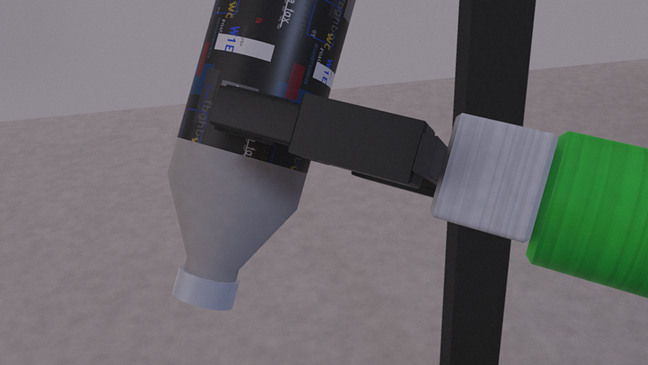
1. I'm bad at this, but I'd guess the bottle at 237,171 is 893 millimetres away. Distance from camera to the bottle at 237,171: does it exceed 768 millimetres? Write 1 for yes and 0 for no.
0
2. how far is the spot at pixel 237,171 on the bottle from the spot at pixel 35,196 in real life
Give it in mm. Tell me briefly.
About 2867 millimetres.
